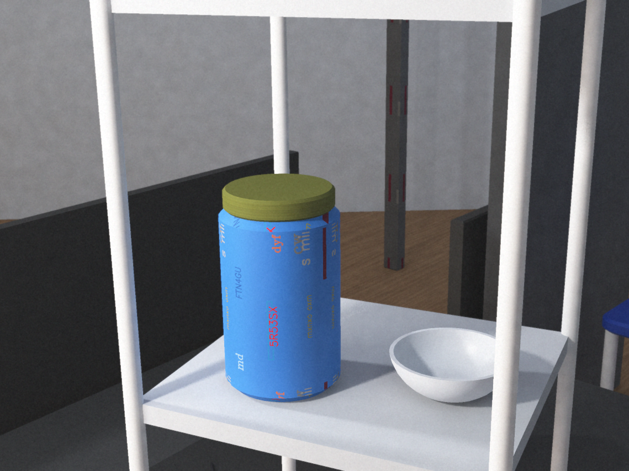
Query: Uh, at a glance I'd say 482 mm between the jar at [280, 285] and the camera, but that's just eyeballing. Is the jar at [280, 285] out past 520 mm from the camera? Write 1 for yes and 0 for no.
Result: 1
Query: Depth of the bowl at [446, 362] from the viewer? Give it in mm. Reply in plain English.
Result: The depth of the bowl at [446, 362] is 692 mm.
